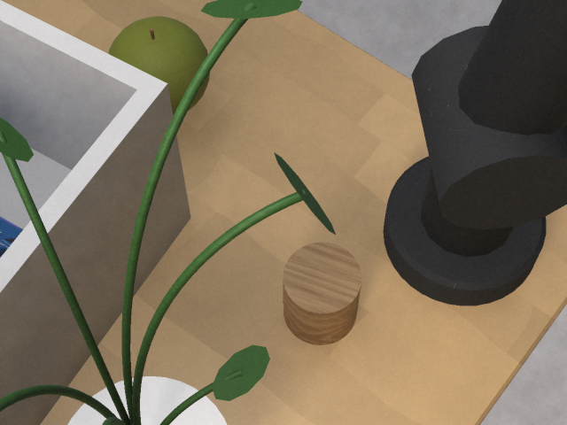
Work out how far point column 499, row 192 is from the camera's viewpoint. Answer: The depth of point column 499, row 192 is 0.602 meters.
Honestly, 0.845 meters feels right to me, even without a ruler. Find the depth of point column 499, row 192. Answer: The camera sees point column 499, row 192 at a depth of 0.602 meters.
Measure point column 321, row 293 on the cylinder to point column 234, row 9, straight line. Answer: The direct distance between point column 321, row 293 on the cylinder and point column 234, row 9 works out to 0.321 meters.
